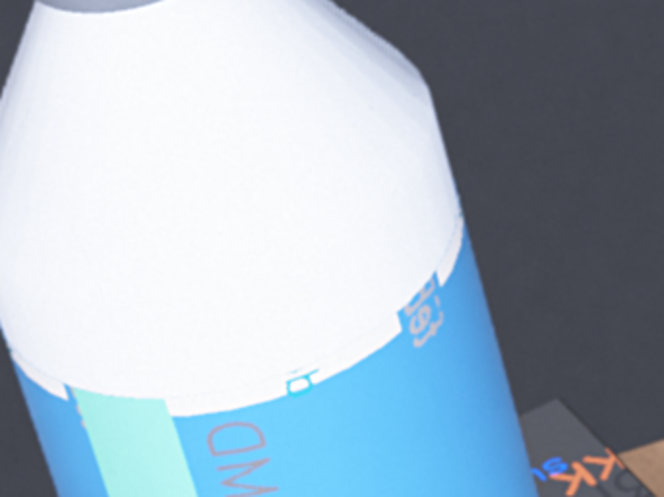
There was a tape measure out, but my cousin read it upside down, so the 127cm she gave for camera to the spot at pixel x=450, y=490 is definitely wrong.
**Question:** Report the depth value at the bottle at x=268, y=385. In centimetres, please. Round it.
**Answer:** 66cm

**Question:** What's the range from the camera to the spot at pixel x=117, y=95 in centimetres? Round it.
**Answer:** 65cm

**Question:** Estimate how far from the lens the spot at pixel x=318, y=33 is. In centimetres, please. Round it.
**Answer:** 66cm

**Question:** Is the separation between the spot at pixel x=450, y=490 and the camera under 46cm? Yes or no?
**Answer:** No

